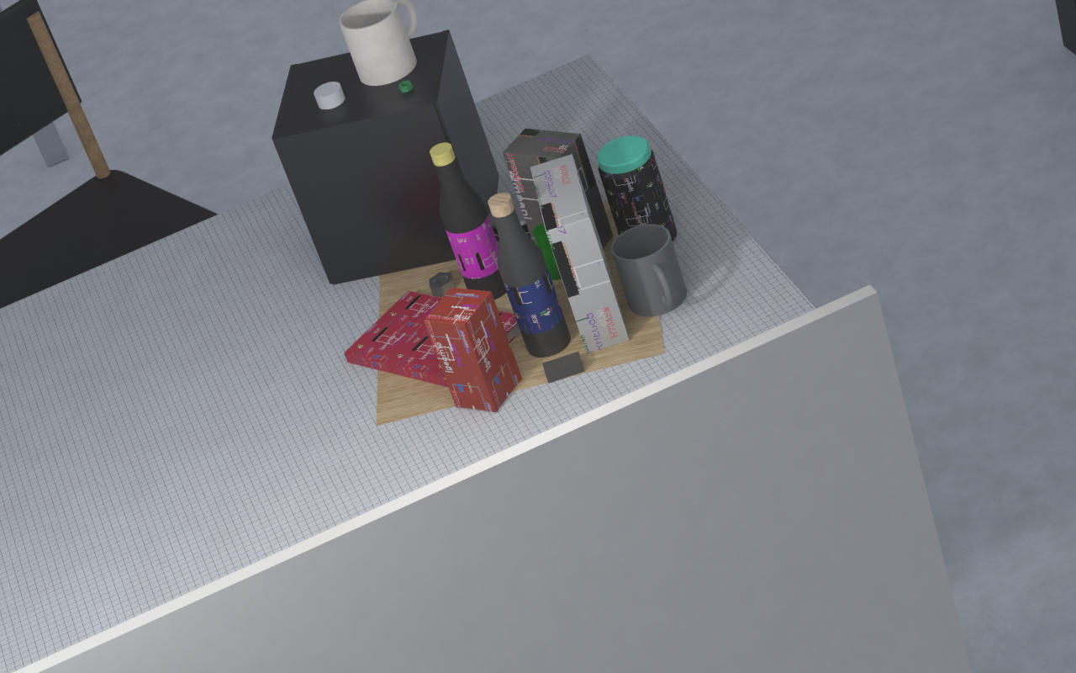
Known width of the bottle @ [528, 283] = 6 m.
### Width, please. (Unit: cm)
Roughly 6 cm. The 6 m figure must have the wrong number or unit.

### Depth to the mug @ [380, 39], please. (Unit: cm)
345 cm

